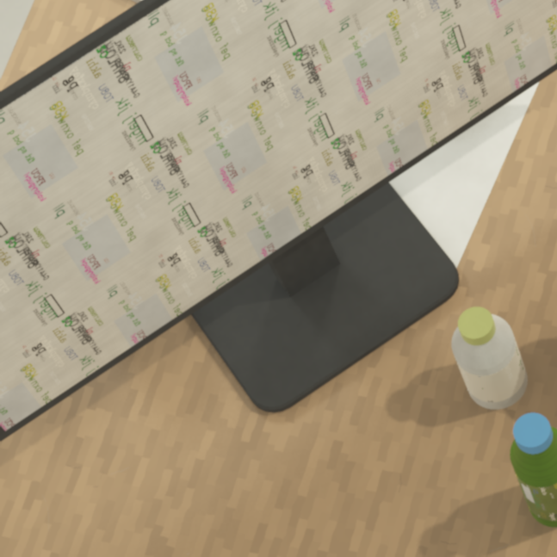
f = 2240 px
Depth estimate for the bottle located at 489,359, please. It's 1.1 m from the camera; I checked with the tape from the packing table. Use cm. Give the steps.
Distance from the camera = 110.0 cm (your figure)
No estimate is needed, so the answer is 110.0 cm.
